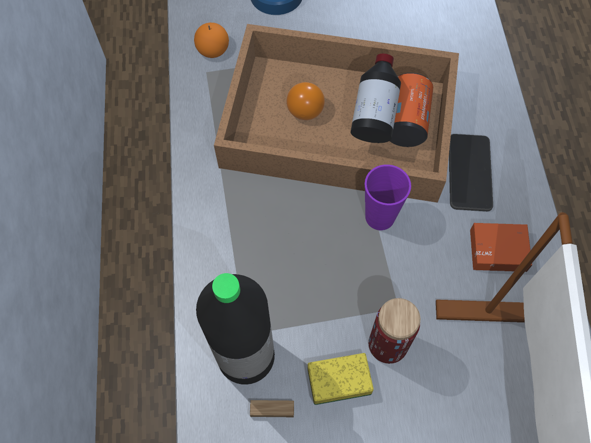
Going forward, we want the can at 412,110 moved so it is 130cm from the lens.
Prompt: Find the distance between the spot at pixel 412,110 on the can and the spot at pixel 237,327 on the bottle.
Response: 53.2cm.

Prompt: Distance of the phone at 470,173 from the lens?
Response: 116.7cm.

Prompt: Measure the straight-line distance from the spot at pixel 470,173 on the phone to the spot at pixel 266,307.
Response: 51.2cm.

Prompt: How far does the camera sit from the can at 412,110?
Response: 114.1cm.

